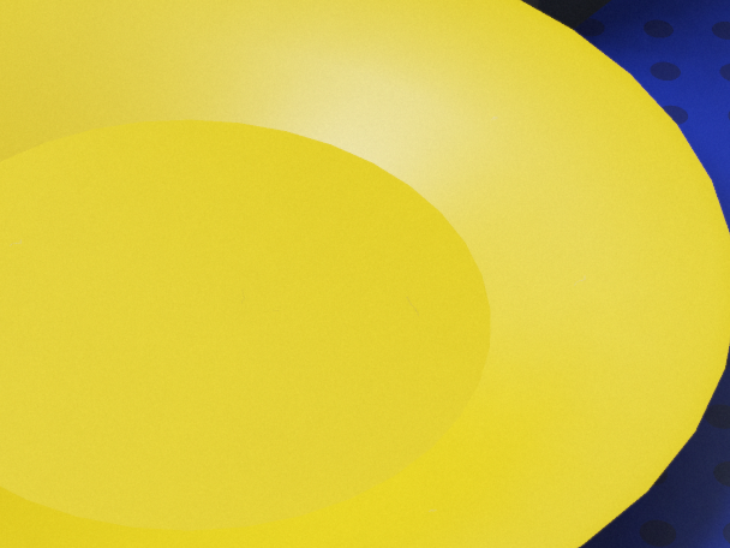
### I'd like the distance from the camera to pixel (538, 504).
About 41 cm.

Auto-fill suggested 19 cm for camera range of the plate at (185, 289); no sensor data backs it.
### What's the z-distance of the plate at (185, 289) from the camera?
About 45.7 cm.

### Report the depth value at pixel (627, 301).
About 44.6 cm.

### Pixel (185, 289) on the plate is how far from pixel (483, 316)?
About 4.7 cm.

